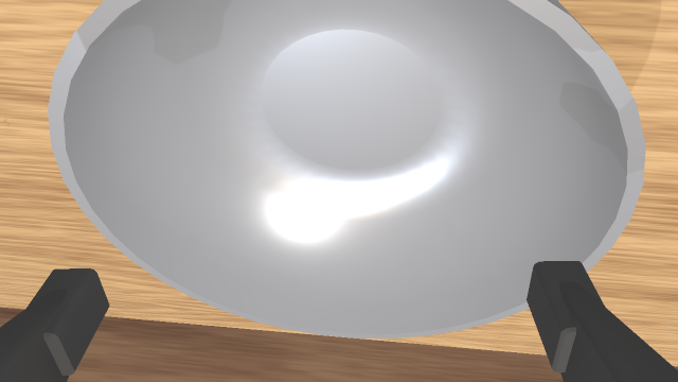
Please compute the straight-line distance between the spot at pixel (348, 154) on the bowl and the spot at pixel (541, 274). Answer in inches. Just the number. 3
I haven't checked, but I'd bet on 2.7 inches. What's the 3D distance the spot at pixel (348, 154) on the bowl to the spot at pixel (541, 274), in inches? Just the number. 3
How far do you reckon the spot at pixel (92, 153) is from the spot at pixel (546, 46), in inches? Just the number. 4
